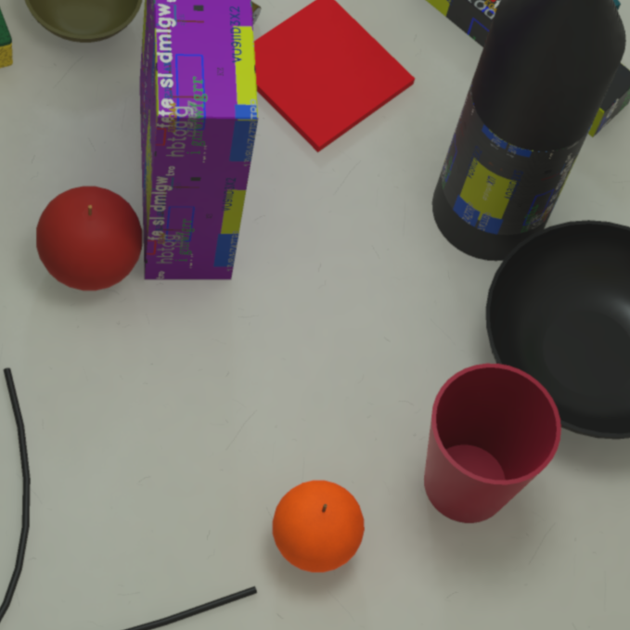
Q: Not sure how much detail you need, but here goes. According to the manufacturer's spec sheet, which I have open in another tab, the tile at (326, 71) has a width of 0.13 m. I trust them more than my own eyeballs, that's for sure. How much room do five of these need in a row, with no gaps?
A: 0.65 m
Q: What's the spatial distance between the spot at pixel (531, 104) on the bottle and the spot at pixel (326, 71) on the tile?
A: about 0.34 m
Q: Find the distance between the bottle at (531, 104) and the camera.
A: about 1.53 m
